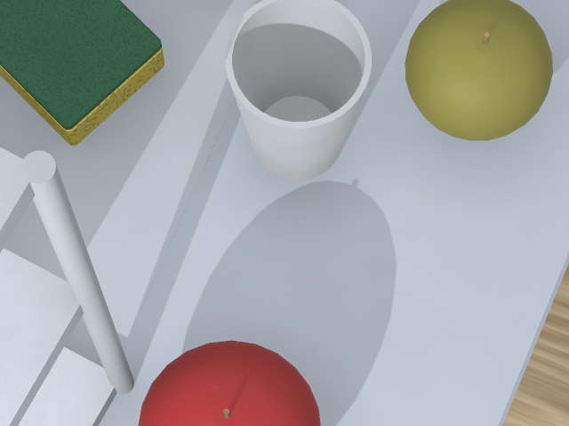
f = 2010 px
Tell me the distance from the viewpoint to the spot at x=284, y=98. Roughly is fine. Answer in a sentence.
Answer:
Its depth is about 39 in.
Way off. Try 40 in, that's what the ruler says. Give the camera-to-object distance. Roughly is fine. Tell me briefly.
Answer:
40 in from the camera.
